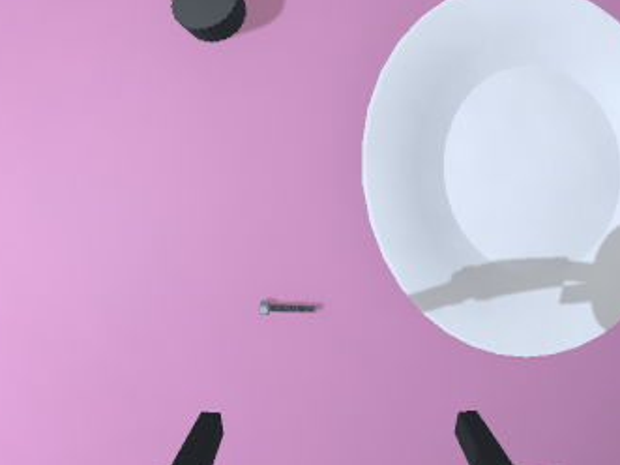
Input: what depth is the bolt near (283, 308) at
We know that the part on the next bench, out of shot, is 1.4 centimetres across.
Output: 24.7 centimetres.
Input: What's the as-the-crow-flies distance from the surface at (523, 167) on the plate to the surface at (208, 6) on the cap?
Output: 20.5 centimetres.
